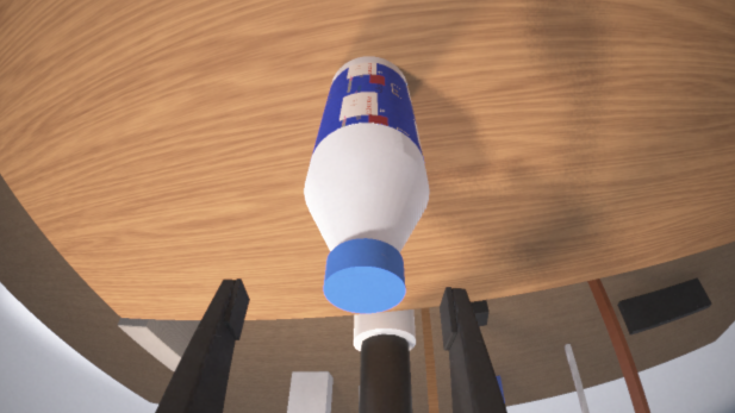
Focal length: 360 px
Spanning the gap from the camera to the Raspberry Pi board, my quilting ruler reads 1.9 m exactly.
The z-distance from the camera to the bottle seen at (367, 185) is 0.141 m.
